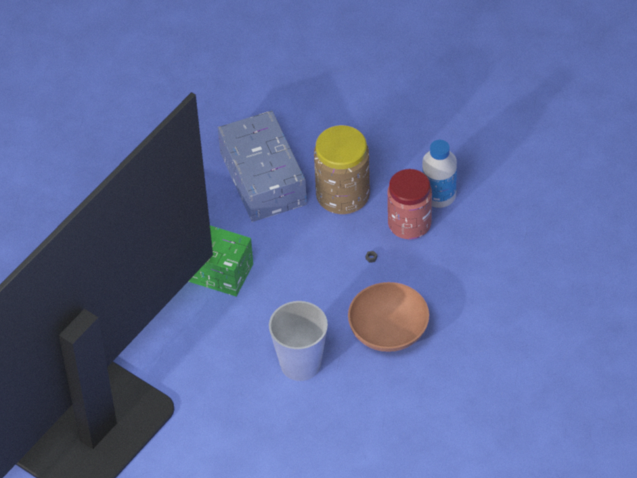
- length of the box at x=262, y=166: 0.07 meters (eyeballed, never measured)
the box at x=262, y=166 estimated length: 0.16 meters
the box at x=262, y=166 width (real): 0.1 meters
